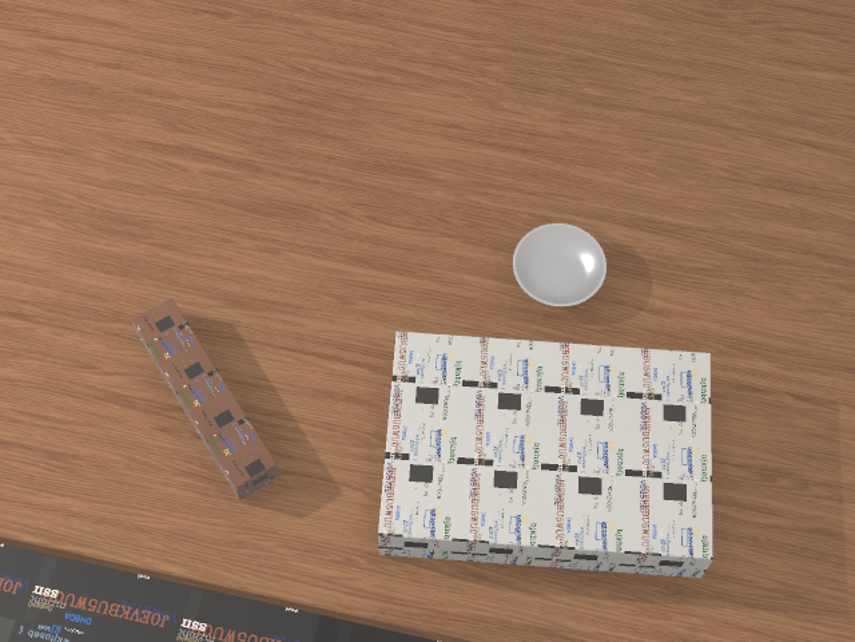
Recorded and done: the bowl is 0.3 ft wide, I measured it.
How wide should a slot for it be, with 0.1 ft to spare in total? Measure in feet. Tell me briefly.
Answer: That comes to 0.4 ft.
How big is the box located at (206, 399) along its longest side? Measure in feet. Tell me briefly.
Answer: Along its longest axis, the box located at (206, 399) measures 0.7 ft.
